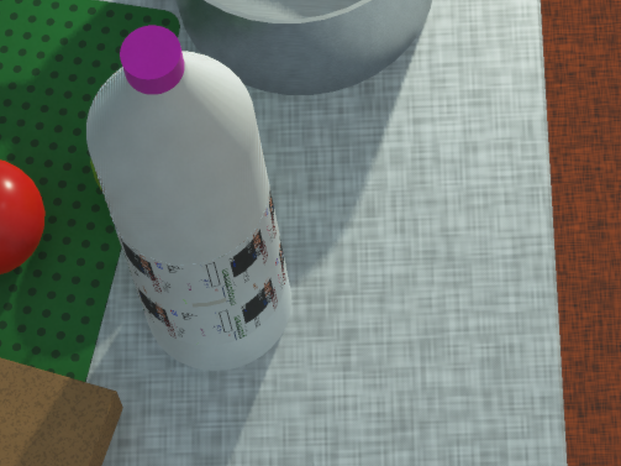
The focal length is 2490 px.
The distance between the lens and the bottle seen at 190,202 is 1.26m.
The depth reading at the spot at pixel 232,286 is 1.37m.
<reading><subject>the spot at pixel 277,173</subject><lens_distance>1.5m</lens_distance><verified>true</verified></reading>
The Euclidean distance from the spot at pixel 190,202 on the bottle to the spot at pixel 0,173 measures 0.23m.
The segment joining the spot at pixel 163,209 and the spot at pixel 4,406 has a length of 0.22m.
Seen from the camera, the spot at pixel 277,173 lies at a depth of 1.5m.
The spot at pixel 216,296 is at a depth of 1.35m.
